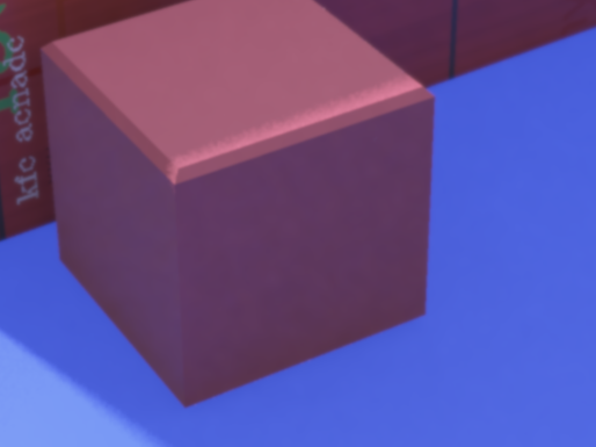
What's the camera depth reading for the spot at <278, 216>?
30 cm.
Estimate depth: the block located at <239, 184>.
29.3 cm.
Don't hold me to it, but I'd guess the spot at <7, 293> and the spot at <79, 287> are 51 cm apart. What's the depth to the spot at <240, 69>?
30.9 cm.
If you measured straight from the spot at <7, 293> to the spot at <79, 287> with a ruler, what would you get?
1.2 cm.
